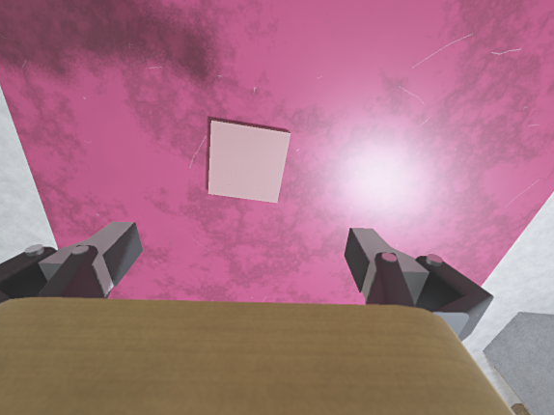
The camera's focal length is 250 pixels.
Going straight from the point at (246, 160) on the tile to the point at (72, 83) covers 14.9 cm.
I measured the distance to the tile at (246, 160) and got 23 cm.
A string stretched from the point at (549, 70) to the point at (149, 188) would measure 36.3 cm.
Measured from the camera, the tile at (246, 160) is 23 cm away.
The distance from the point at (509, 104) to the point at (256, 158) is 22.4 cm.
